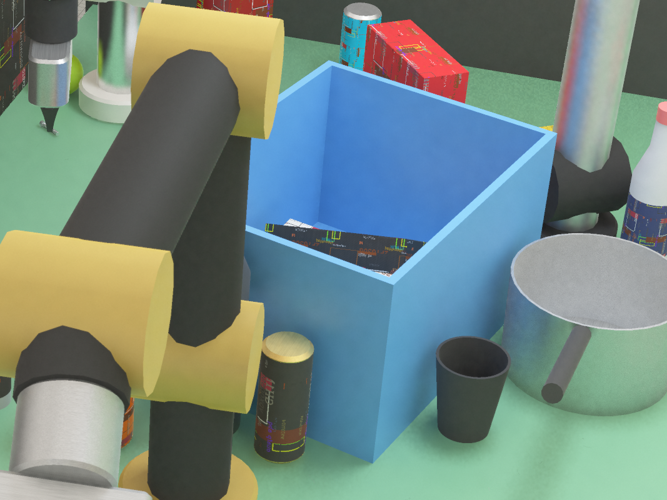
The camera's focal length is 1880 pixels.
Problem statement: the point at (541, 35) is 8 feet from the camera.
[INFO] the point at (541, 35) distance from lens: 8 feet
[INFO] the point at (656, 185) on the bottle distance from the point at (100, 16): 2 feet
